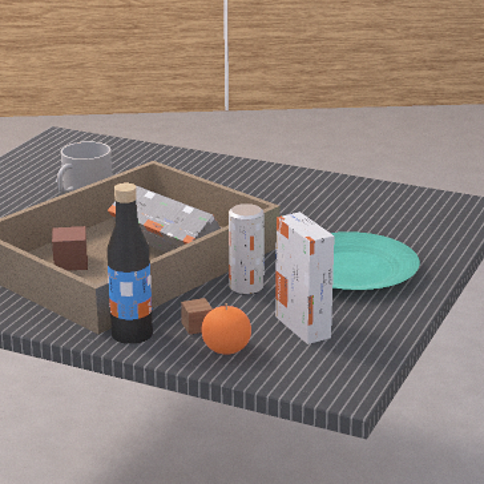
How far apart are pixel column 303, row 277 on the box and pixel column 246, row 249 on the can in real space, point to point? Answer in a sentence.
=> I'd say 0.16 m.
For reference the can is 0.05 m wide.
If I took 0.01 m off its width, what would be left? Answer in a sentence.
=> That would be 0.04 m.
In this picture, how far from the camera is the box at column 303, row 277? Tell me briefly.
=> Depth: 1.73 m.
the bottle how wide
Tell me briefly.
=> 0.06 m wide.
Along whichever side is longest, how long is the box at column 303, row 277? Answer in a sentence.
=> It's 0.17 m long.
